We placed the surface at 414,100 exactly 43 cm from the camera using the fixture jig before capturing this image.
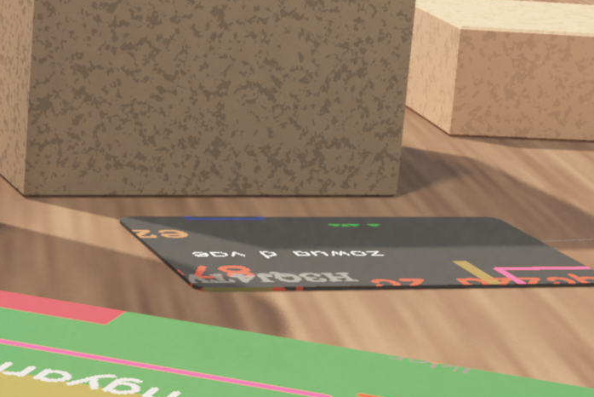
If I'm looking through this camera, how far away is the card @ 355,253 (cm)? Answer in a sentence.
The camera sees the card @ 355,253 at a depth of 30.2 cm.
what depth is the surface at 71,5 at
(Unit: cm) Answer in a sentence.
Measured from the camera, the surface at 71,5 is 31.7 cm away.
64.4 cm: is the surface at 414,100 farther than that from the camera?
Nope.
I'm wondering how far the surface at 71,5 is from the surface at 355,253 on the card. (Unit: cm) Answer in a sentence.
Measured in 3D, the distance from the surface at 355,253 on the card to the surface at 71,5 is 5.9 cm.
